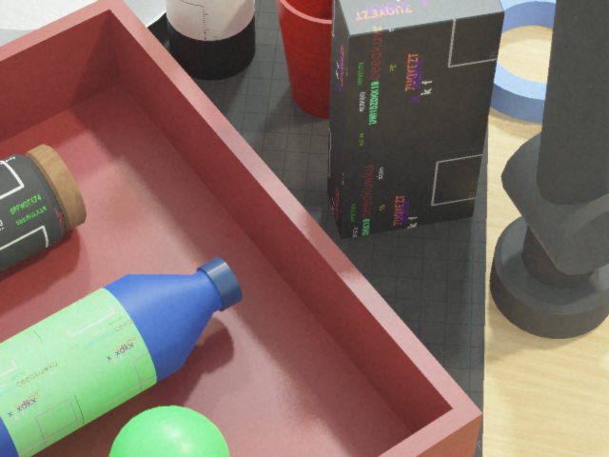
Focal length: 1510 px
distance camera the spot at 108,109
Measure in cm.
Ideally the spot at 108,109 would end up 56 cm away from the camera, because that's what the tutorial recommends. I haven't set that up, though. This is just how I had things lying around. 101.9 centimetres.
